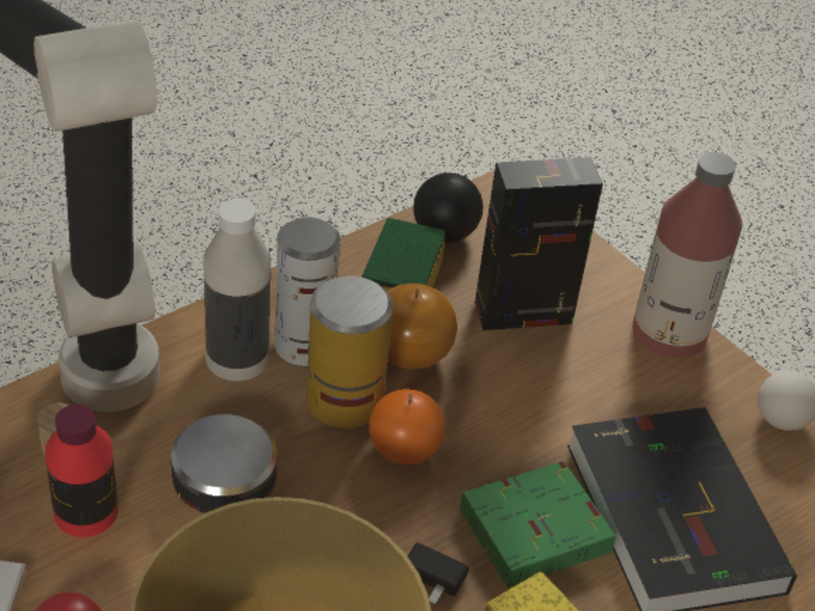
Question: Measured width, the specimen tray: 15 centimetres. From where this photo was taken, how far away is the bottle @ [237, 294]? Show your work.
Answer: True span ≈ 5.4 cm
Endpoints: (204, 290), (269, 290)
Apparent span = 269 − 204 = 65 px
Focal length ≈ 1470 px
Distance = focal length × true span ÷ apparent span = 1470 × 5.4 ÷ 65 = 122.1 cm
